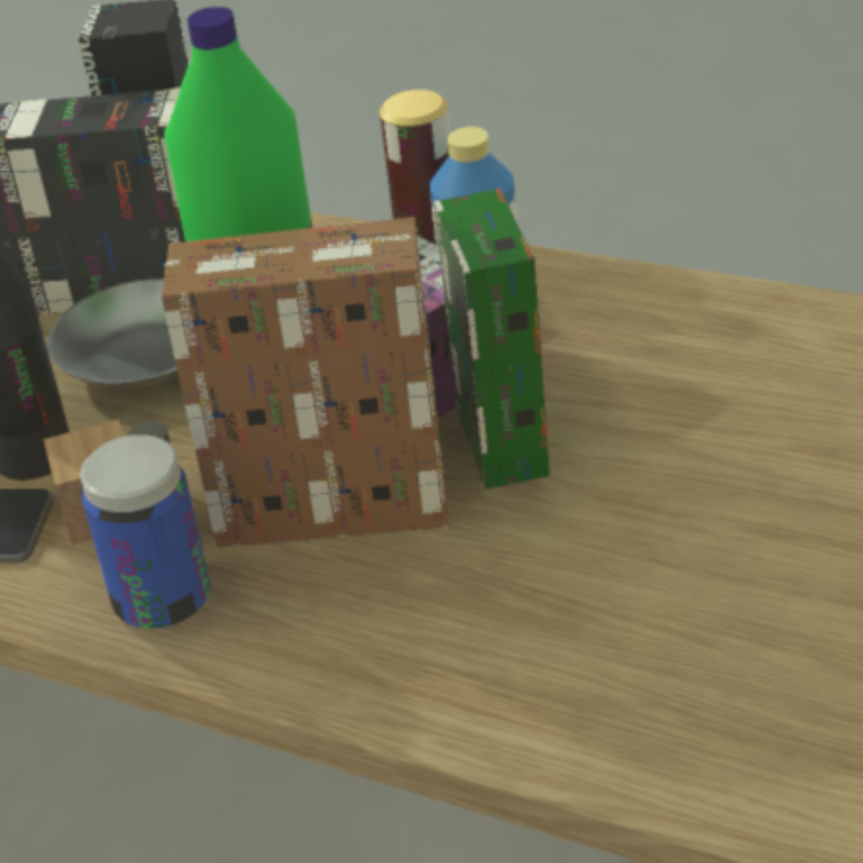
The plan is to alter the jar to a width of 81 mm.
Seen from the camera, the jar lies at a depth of 1075 mm.
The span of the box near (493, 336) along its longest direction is 197 mm.
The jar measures 63 mm across.
